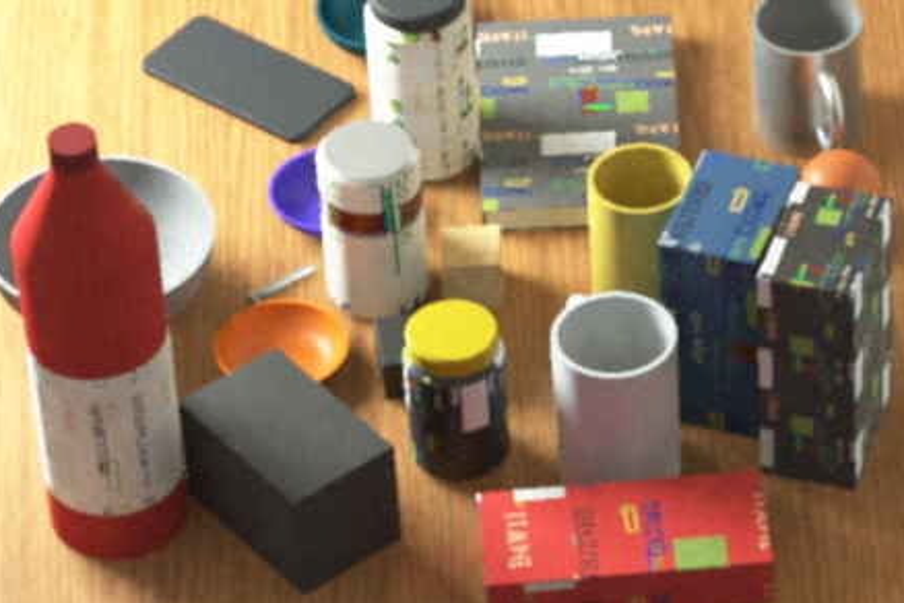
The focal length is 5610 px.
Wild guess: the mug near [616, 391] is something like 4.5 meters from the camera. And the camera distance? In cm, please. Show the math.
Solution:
Real size ≈ 11.7 cm
Endpoints: (611, 293), (621, 479)
Size in pixels = √((621 - 611)² + (479 - 293)²) = 186 px
Distance = focal length × real size / size in pixels = 5610 × 11.7 / 186 = 352.9 cm
